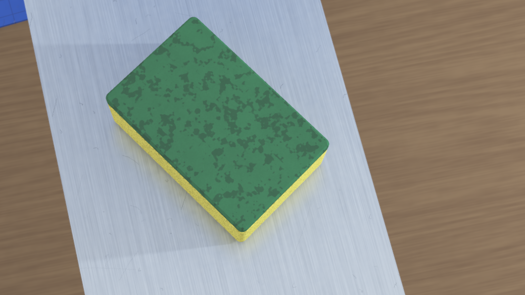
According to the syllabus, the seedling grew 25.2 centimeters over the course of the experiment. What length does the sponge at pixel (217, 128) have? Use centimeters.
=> 9.6 centimeters
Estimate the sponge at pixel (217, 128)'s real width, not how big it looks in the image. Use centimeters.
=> 6.5 centimeters
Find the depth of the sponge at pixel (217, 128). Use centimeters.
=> 44.2 centimeters
